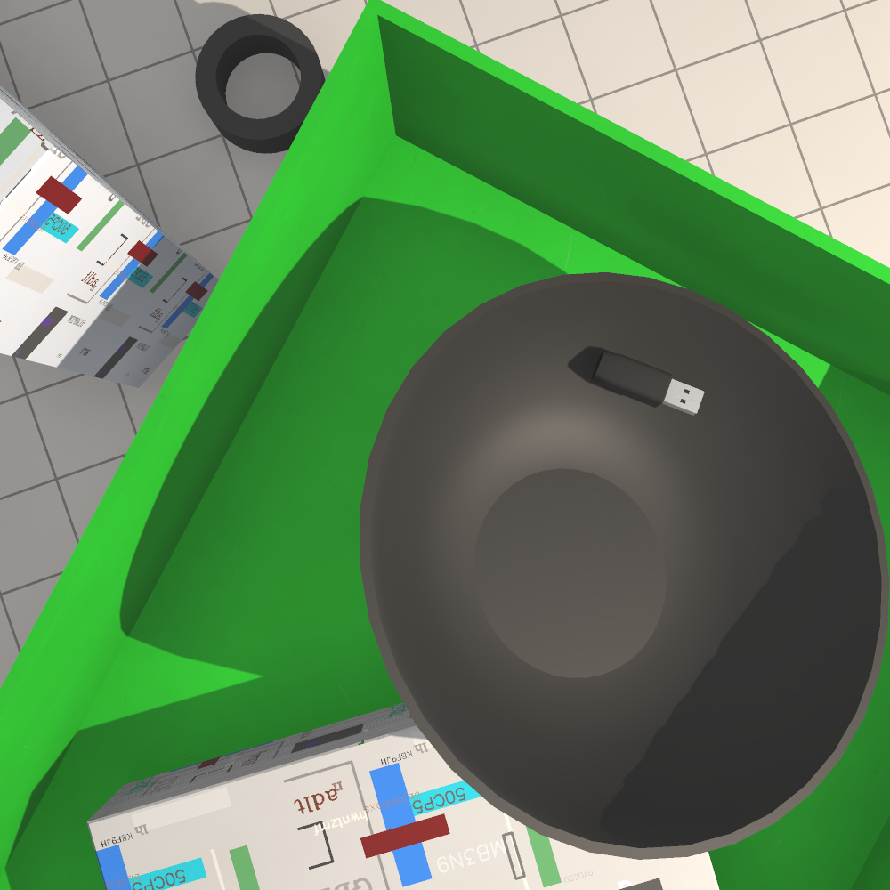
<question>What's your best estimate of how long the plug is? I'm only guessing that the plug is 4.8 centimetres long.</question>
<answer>3.7 centimetres</answer>
